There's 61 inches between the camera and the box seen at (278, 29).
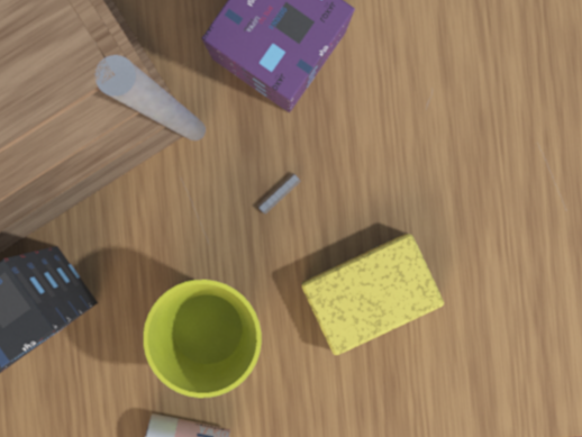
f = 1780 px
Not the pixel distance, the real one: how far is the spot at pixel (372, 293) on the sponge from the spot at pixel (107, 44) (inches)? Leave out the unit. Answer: 23.6
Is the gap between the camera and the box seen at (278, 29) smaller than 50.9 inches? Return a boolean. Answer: False
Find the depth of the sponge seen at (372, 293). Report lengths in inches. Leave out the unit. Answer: 69
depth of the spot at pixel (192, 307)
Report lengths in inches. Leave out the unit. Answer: 70.6
